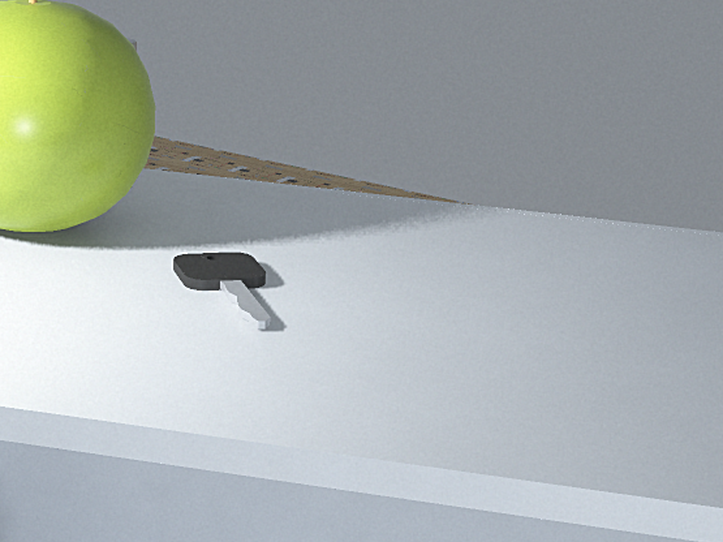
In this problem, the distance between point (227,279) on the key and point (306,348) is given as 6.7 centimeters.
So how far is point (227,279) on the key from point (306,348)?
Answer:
It's 6.7 centimeters.
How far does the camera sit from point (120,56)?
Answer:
74 centimeters from the camera.
